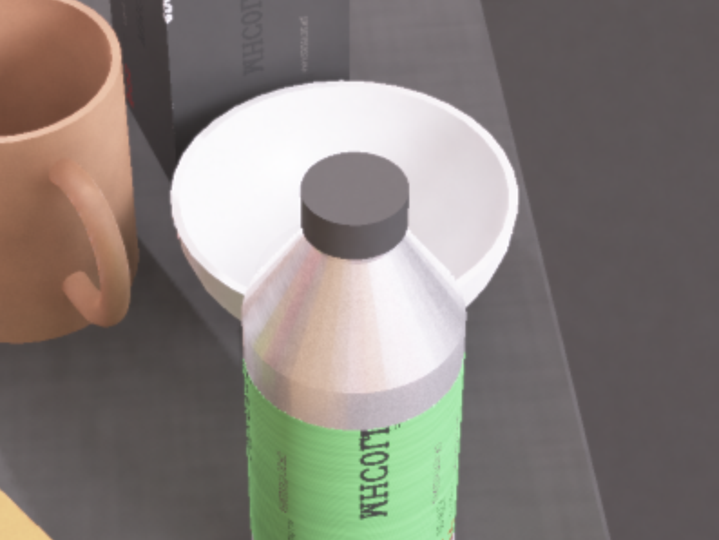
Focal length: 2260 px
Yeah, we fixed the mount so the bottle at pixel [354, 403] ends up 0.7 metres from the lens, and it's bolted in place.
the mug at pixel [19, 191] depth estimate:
0.824 metres
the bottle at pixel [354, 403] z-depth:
0.7 metres
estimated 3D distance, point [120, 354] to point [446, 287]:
0.202 metres
